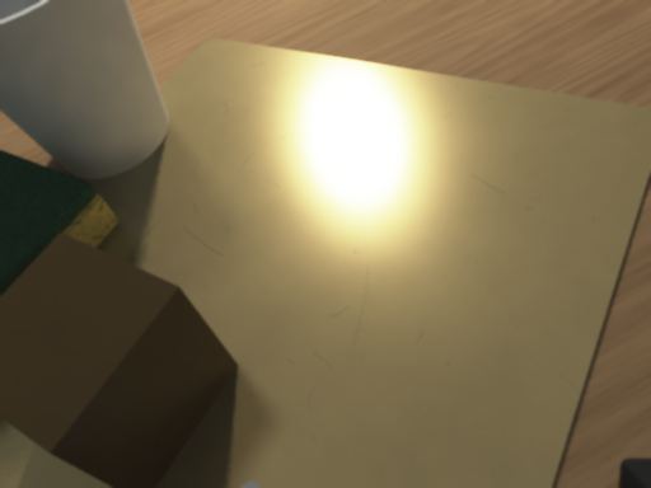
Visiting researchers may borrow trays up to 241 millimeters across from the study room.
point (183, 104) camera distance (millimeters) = 297
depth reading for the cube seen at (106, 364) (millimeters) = 153
